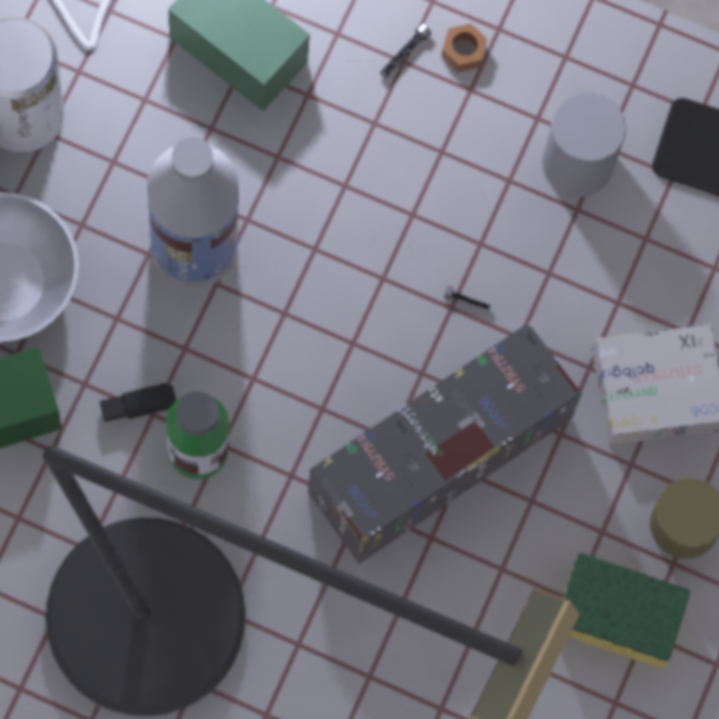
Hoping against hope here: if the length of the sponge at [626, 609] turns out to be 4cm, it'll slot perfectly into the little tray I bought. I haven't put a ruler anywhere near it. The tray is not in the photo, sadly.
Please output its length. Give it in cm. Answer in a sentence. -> The longest visible dimension of the sponge at [626, 609] is 9cm.
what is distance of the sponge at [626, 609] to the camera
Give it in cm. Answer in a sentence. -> The range from the camera to the sponge at [626, 609] is 233cm.
